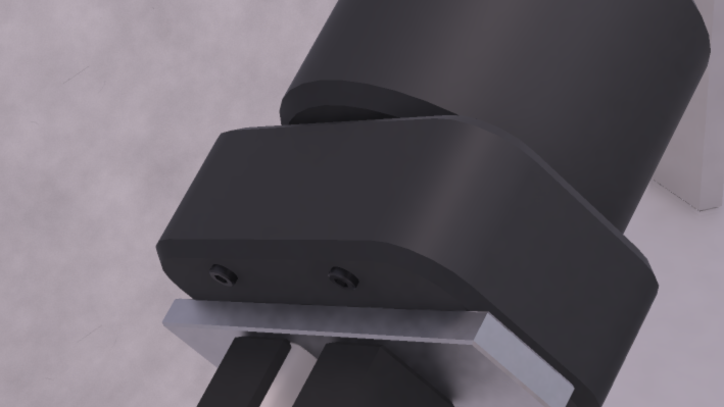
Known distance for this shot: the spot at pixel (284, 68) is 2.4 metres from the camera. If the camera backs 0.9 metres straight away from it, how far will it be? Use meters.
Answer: It works out to 3.3 metres.
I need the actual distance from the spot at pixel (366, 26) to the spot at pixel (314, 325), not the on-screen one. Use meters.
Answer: 0.067 metres
